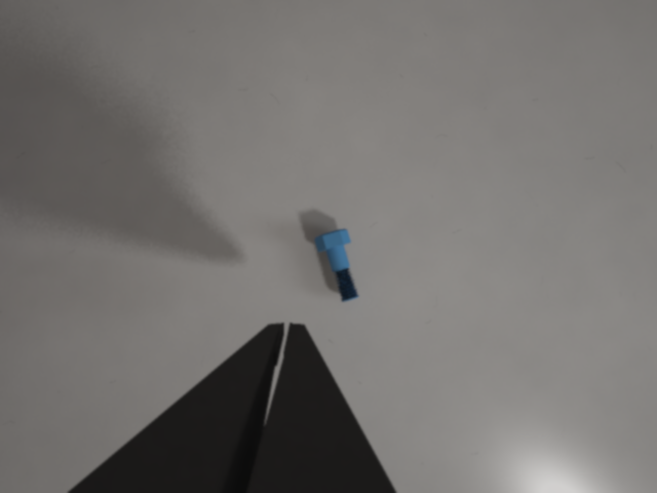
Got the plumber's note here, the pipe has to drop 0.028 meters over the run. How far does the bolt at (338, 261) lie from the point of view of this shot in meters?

0.149

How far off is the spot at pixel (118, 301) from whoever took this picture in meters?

0.158

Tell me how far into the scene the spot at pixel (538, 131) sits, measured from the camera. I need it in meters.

0.164

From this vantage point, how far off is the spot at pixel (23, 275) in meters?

0.158

